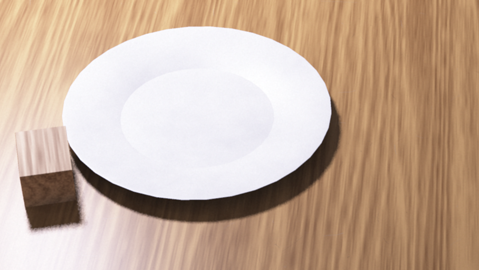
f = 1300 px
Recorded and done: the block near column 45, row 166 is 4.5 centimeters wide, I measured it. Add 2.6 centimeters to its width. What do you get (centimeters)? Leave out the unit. 7.1
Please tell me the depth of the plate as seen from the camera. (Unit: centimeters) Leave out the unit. 123.5
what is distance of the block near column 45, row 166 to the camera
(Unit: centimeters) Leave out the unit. 113.4
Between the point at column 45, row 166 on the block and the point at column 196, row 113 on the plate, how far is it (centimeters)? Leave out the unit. 17.1
